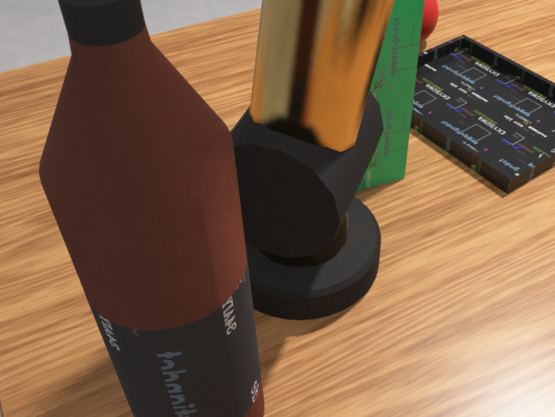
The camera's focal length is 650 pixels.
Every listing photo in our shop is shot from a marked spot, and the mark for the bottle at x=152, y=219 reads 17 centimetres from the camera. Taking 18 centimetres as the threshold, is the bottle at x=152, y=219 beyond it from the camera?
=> No
